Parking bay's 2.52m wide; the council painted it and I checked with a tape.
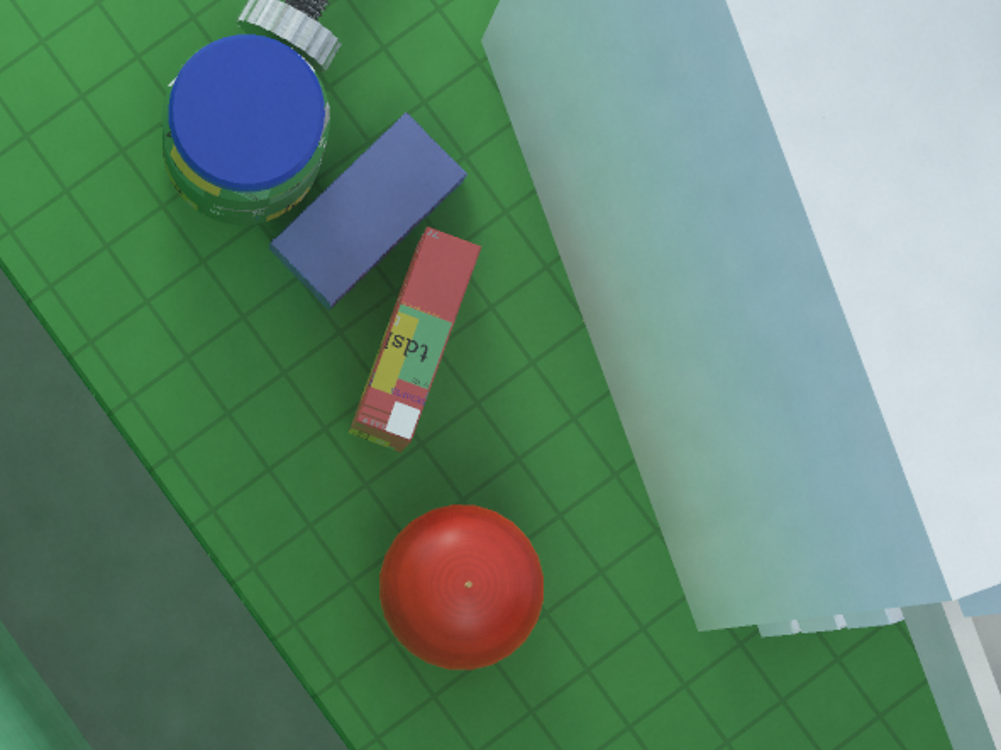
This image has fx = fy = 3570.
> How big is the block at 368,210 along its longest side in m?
About 0.09m.
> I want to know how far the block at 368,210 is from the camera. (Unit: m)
About 1.64m.
